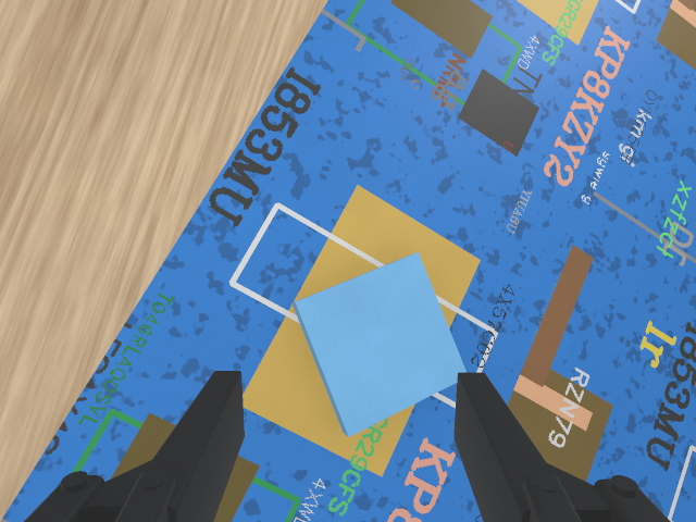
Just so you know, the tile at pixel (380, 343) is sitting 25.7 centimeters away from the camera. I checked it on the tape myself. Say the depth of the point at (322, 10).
roughly 28.5 centimeters
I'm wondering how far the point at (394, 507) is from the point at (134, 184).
roughly 21.7 centimeters
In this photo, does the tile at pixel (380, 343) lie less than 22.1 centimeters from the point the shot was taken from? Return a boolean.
false
